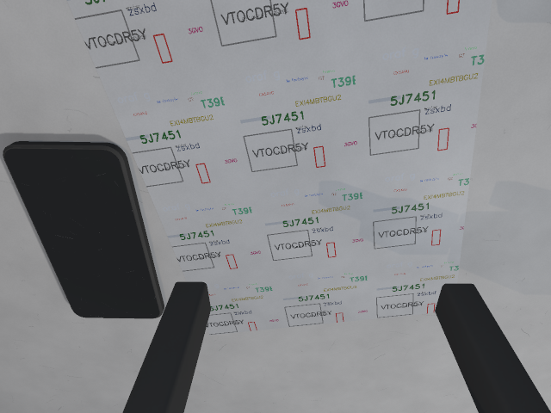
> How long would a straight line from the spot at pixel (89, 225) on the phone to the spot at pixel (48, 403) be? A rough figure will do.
I'd say 26 cm.
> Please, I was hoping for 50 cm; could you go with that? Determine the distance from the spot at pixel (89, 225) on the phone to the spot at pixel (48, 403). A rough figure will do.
It comes to 26 cm.
